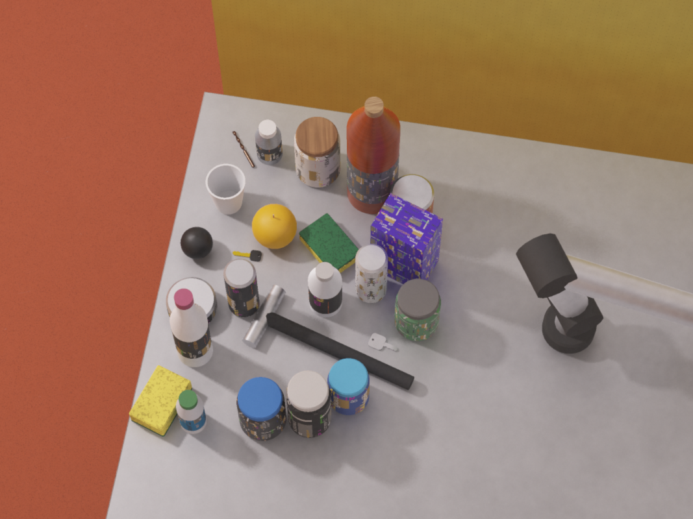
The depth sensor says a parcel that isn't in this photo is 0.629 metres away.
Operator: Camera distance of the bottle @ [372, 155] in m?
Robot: approx. 2.94 metres
